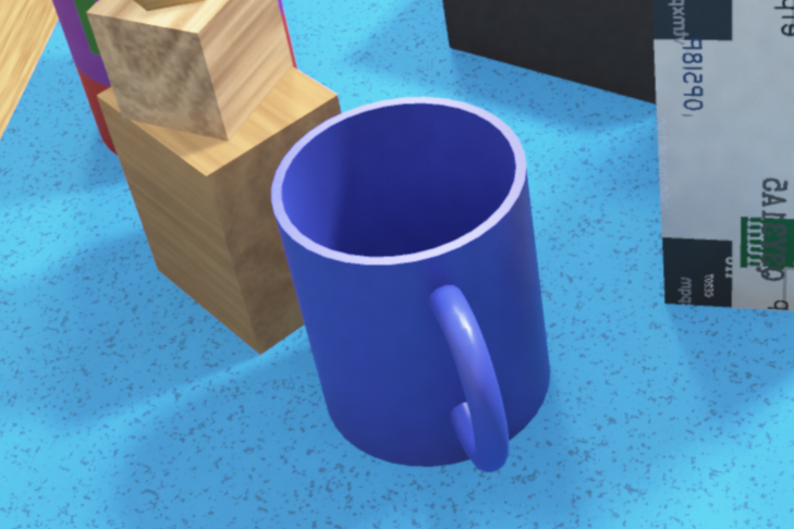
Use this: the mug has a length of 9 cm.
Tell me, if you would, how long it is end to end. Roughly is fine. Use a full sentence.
Along its longest axis, the mug measures 9 cm.
